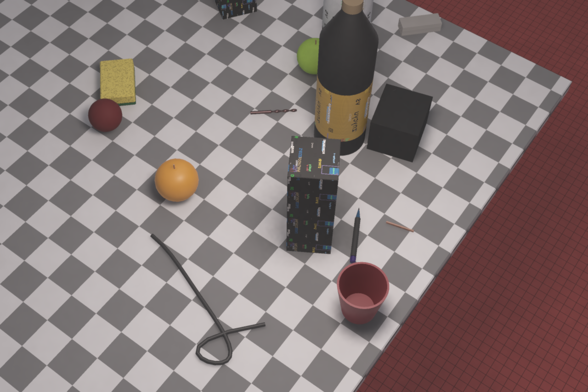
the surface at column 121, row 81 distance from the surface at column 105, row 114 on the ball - 10 centimetres.
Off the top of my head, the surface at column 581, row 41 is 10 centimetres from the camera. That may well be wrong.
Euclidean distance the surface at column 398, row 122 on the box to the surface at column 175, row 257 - 41.9 centimetres.
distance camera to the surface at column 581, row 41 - 261.8 centimetres.
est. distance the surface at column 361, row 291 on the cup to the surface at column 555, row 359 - 101 centimetres.
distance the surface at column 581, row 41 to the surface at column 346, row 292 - 179.1 centimetres.
